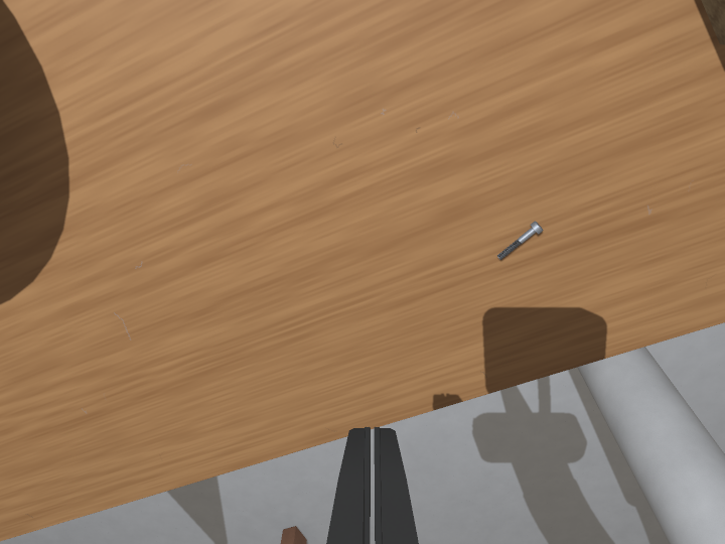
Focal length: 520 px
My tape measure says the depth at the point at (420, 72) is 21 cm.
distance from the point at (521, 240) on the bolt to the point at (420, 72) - 9 cm
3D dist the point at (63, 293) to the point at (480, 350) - 22 cm
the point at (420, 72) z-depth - 21 cm
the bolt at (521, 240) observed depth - 24 cm
